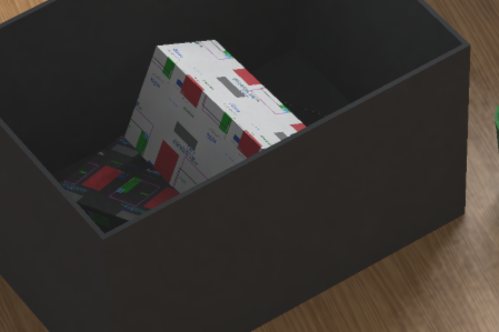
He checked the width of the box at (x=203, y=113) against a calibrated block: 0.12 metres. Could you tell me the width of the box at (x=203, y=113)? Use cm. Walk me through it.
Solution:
Actual span: about 12.0 cm, as given
Answer: 12.0 cm
